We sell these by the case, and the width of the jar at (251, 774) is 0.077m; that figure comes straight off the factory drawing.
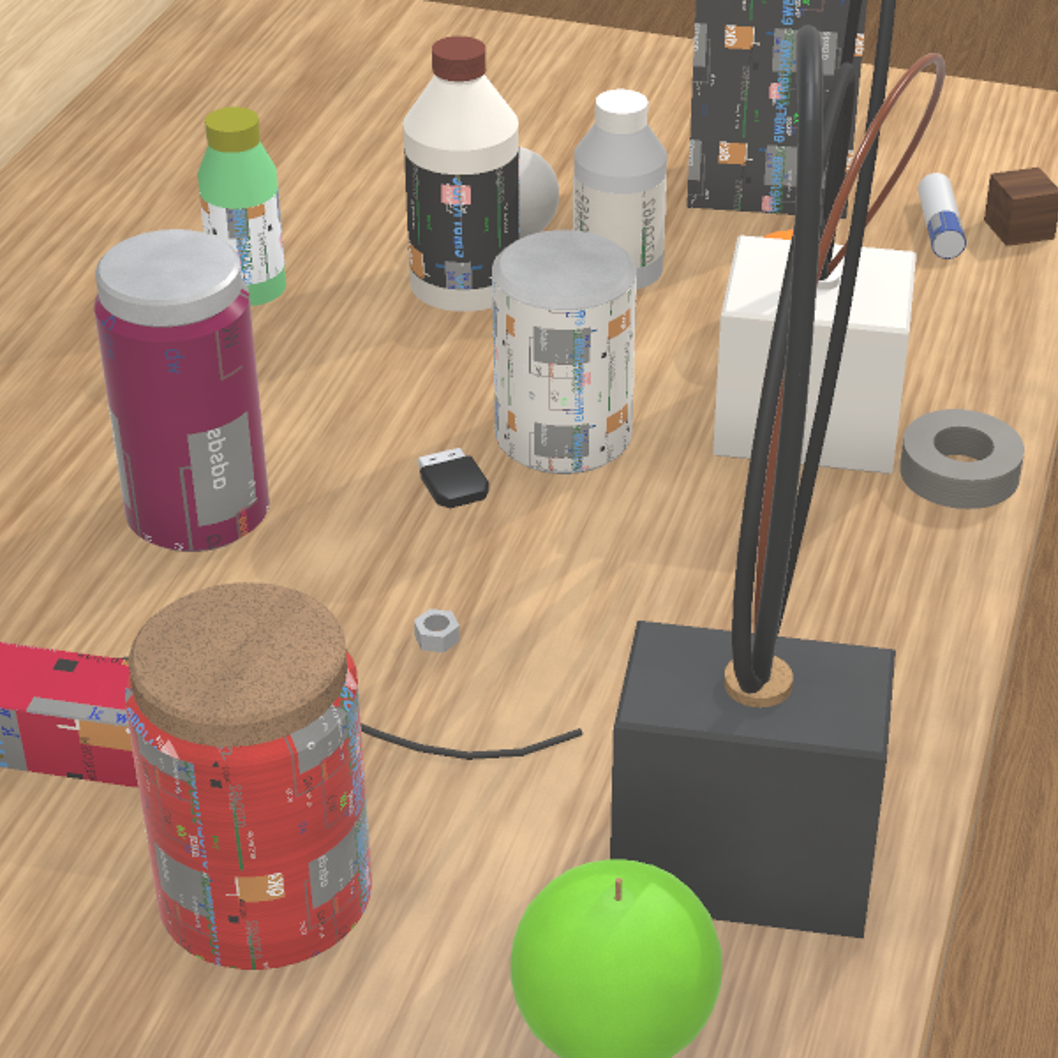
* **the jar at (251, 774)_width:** 0.077m.
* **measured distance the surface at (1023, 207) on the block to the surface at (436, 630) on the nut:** 0.447m.
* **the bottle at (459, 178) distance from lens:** 1.102m.
